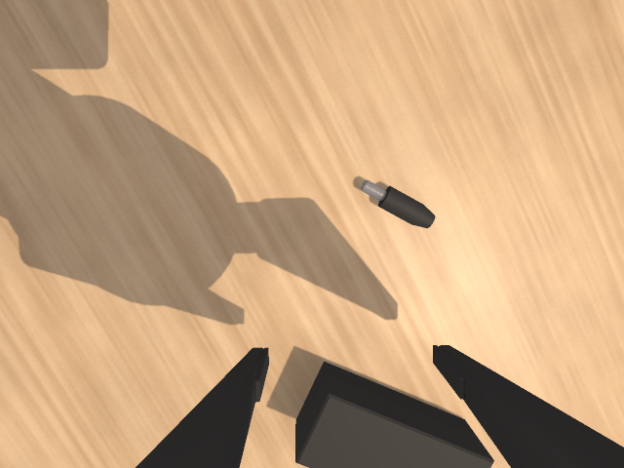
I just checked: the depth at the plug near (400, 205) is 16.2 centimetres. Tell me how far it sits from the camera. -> 16.2 centimetres
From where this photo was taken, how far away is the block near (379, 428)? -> 15.3 centimetres
